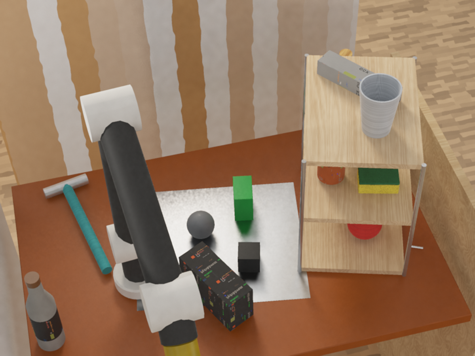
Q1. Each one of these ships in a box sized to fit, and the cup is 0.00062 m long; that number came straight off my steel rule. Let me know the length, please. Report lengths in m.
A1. Roughly 0.13 m. The 0.00062 m figure must have the wrong number or unit.

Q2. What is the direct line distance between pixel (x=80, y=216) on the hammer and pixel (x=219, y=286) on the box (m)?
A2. 0.43 m

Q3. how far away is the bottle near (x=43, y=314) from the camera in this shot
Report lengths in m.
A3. 1.94 m

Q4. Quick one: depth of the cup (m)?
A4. 1.85 m

